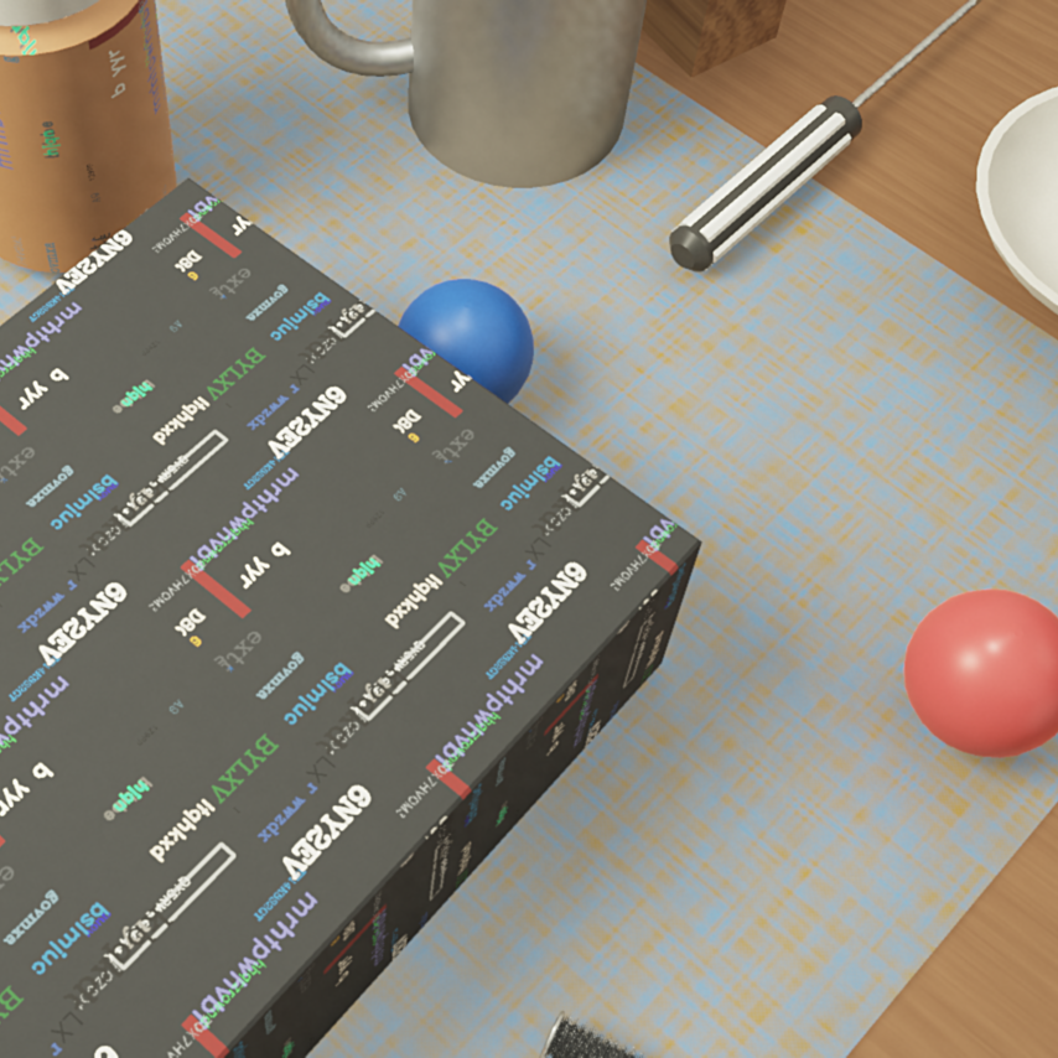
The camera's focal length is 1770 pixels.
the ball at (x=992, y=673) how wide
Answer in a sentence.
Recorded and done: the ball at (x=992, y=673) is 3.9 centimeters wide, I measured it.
The true width of the ball at (x=992, y=673) is 3.9 centimeters.
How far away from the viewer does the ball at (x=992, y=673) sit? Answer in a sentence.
The range from the camera to the ball at (x=992, y=673) is 40 centimeters.
